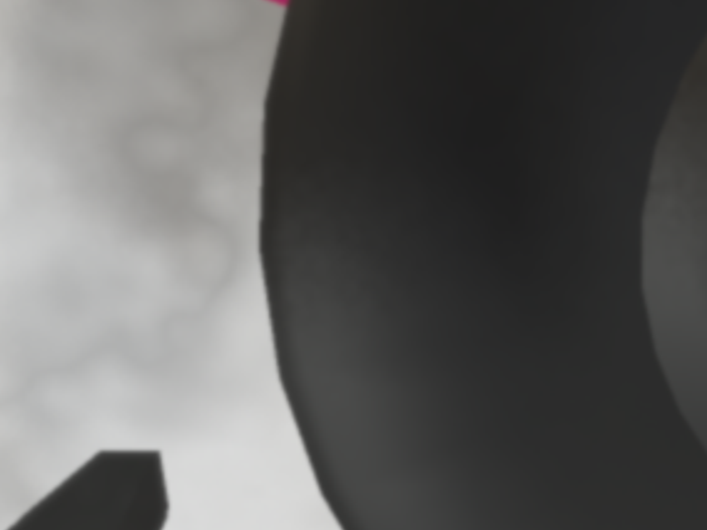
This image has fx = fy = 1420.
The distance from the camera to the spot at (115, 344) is 0.16 m.
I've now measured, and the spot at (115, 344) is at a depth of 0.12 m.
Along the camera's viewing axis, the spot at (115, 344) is 0.12 m out.
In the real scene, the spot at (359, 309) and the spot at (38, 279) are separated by 0.03 m, point to point.
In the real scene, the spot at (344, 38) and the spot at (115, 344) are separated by 0.04 m, point to point.
